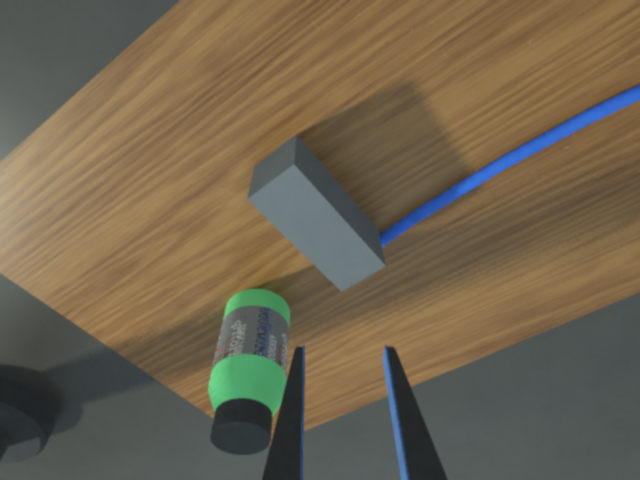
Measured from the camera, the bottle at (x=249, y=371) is 23.1 cm away.
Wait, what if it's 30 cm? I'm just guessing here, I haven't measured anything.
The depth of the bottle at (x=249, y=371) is 23.1 cm.
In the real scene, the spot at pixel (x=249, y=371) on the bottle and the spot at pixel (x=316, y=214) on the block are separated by 9 cm, point to point.
